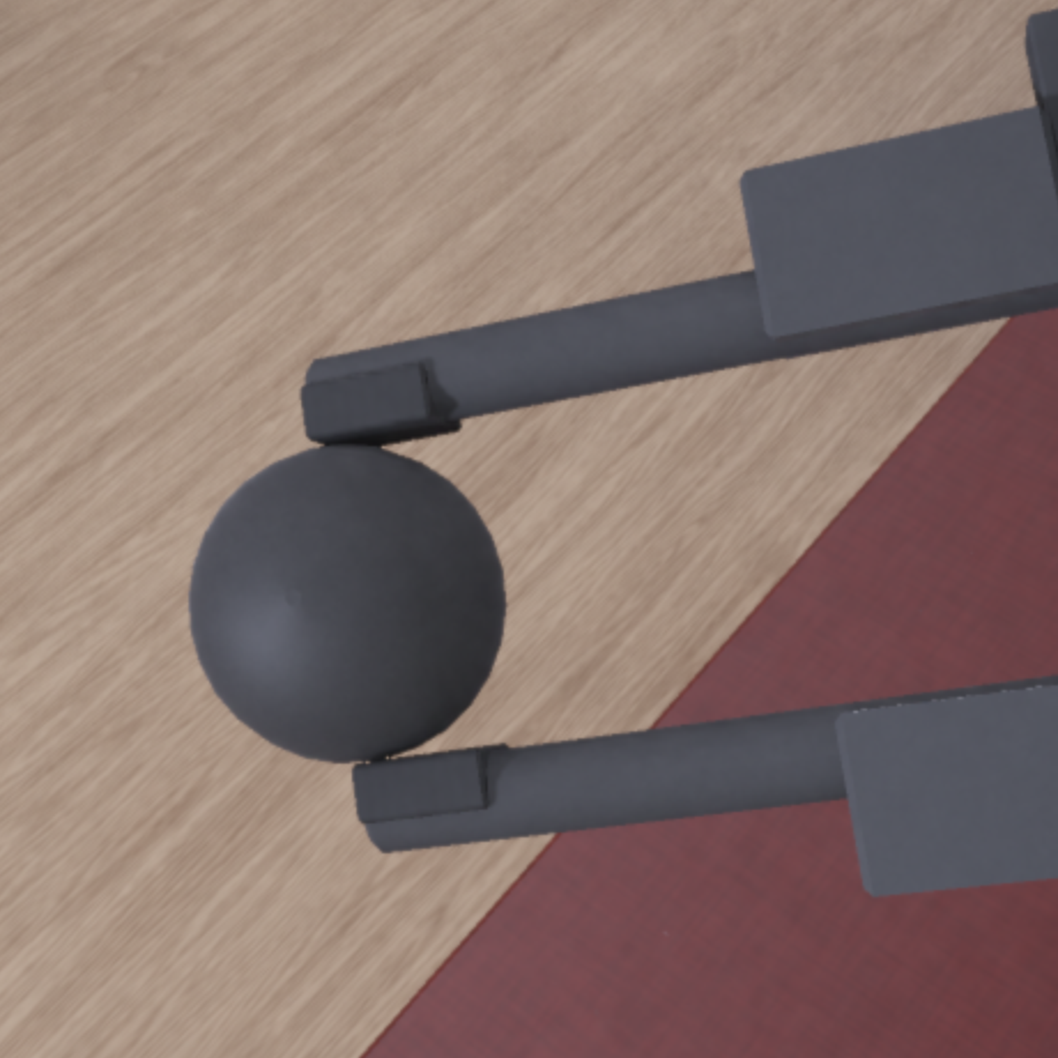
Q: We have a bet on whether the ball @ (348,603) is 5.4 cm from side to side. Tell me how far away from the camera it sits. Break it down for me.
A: Real size: about 4.1 cm
Endpoints: (189, 603), (504, 603)
Size in pixels = 504 - 189 = 315 px
Focal length: about 1850 px
Distance = focal length * real size / size in pixels = 1850 * 4.1 / 315 = 24.1 cm
